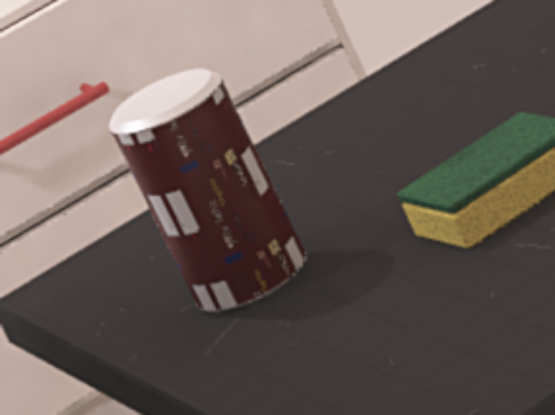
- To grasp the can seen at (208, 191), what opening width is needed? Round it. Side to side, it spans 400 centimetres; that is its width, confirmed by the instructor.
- I think there's been a mix-up: it looks like 6 centimetres, not 400 centimetres.
